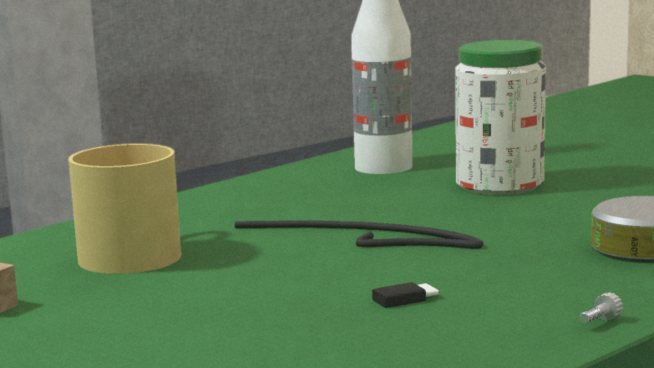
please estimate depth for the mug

46.7 in

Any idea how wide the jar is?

3.3 in

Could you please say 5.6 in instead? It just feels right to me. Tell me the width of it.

3.3 in

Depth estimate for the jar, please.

53.2 in

